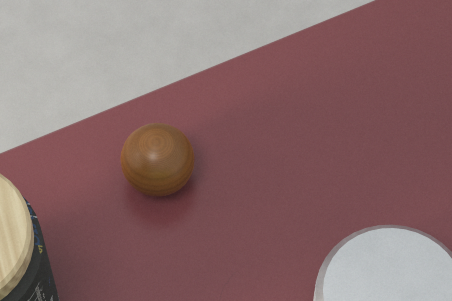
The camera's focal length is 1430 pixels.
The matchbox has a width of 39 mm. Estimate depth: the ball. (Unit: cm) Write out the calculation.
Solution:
Actual span ≈ 4.2 cm
Edges: (121, 164), (194, 154)
Span in the image = sqrt((194 - 121)^2 + (164 - 154)^2) = 74 px
Depth = focal length * actual span / span in the image = 1430 * 4.2 / 74 = 81.2 cm
